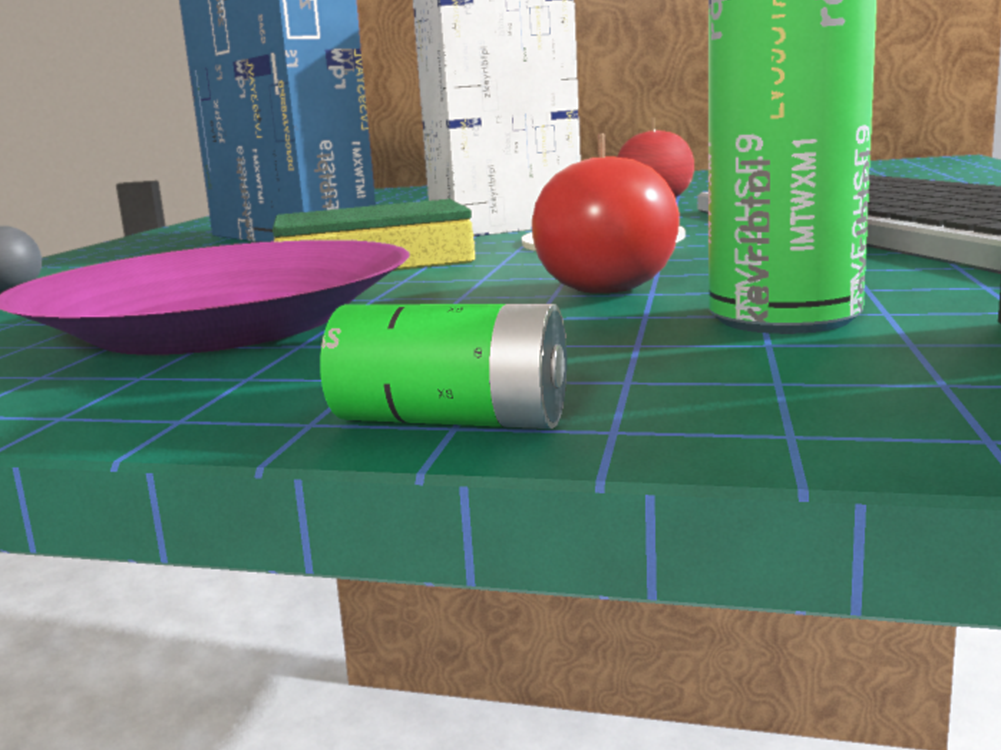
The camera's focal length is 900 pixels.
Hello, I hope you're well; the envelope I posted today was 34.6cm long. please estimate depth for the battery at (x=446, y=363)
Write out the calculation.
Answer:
Real size ≈ 6.5 cm
Opposite edges: (320, 366), (565, 366)
Size in pixels = 565 − 320 = 245 px
Depth = focal length × real size ÷ size in pixels = 900 × 6.5 ÷ 245 = 23.9 cm
